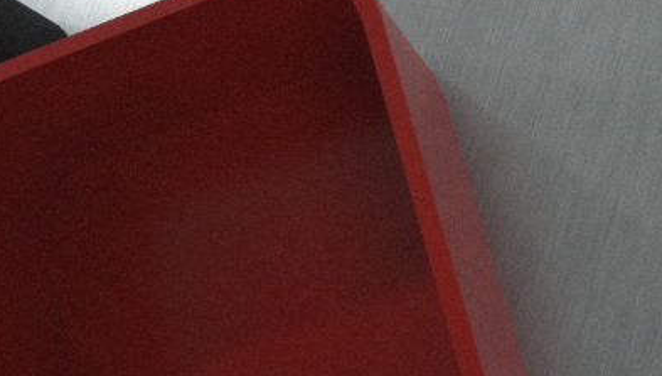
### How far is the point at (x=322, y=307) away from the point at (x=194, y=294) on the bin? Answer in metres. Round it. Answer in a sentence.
The vector from the point at (x=194, y=294) on the bin to the point at (x=322, y=307) has a length of 0.04 metres.

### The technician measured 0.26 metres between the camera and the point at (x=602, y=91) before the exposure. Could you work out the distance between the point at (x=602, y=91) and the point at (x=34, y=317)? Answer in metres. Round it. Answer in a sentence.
Between the point at (x=602, y=91) and the point at (x=34, y=317), the distance is 0.18 metres.

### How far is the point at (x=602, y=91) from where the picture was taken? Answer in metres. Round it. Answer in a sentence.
In camera coordinates, the point at (x=602, y=91) has a depth of 0.26 metres.

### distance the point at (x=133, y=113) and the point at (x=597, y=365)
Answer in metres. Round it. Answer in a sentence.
Measured point to point, the point at (x=133, y=113) and the point at (x=597, y=365) are 0.15 metres apart.

